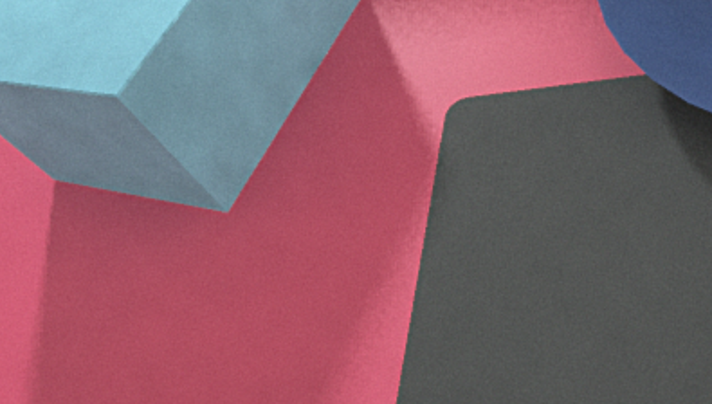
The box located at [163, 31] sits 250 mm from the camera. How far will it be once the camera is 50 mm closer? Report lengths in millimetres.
200

